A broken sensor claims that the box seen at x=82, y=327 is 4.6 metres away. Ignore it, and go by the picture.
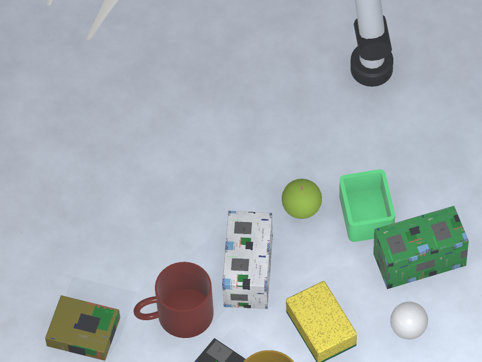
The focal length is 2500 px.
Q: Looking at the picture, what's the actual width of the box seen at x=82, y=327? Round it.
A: 0.1 metres
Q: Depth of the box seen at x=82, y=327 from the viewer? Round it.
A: 3.7 metres
